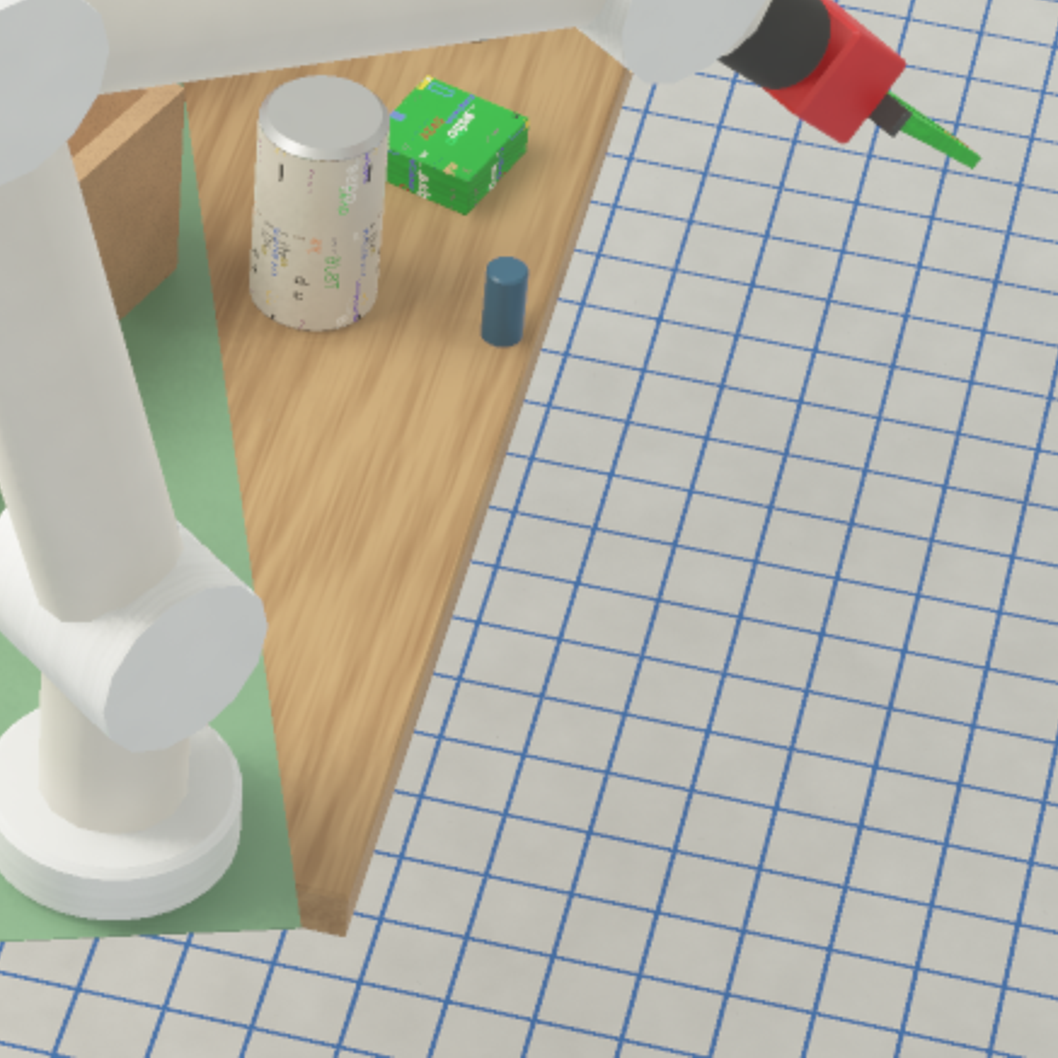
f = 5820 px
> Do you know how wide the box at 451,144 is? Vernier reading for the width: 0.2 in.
About 0.2 feet, going by the photo. Is 0.2 in a typo?
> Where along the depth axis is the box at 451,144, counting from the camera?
10 feet
